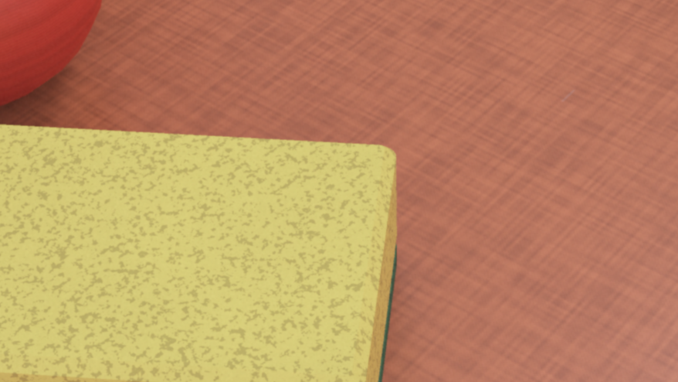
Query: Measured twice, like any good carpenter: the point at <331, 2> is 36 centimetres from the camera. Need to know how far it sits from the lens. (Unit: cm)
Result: 36
